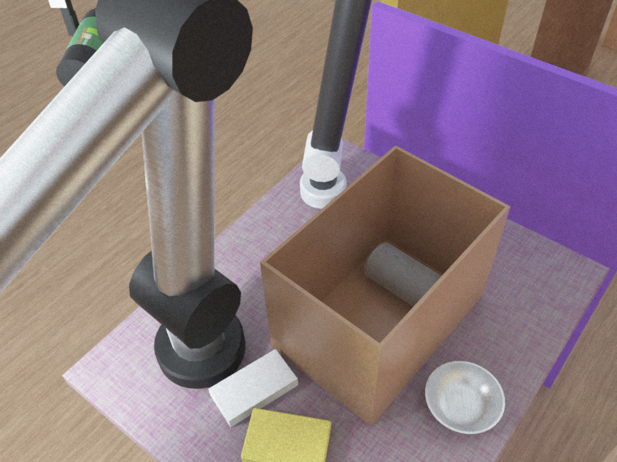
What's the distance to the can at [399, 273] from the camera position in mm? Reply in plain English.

It's roughly 1019 millimeters from the lens.

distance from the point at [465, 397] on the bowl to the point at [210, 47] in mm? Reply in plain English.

approx 629 millimeters

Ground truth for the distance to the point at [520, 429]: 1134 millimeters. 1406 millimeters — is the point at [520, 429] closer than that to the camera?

Yes

